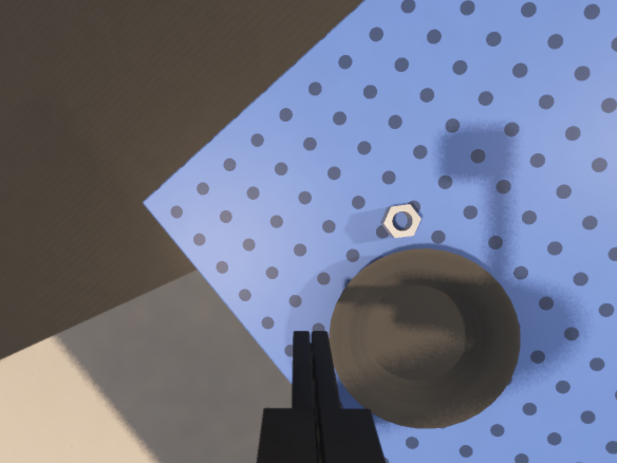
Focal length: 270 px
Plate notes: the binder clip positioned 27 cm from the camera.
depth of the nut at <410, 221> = 22 cm
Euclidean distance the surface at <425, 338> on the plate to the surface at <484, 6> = 28 cm
